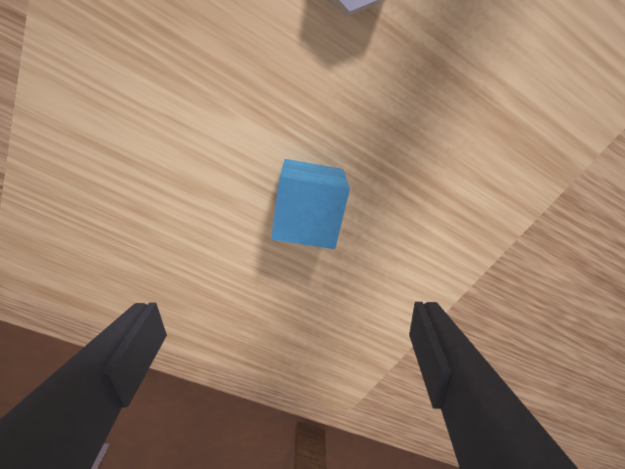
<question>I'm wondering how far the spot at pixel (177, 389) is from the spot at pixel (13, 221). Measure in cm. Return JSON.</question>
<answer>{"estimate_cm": 161.6}</answer>
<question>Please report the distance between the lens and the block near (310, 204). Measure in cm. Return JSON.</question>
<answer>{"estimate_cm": 18.8}</answer>
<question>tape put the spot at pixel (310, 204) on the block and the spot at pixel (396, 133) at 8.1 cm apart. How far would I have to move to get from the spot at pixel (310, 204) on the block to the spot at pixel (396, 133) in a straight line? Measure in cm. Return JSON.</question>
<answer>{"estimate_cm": 8.1}</answer>
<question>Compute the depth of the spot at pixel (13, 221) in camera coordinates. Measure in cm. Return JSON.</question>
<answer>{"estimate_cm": 24.8}</answer>
